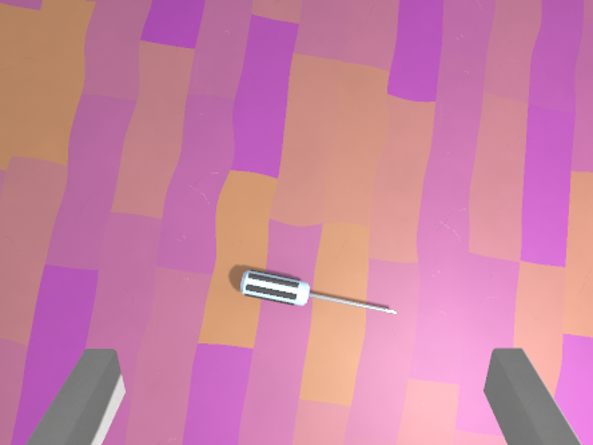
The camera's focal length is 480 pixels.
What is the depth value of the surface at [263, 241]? around 43 cm
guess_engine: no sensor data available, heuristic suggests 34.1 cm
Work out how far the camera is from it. around 43 cm
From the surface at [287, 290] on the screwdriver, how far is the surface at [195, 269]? around 8.6 cm
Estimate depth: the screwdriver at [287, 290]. around 40.4 cm
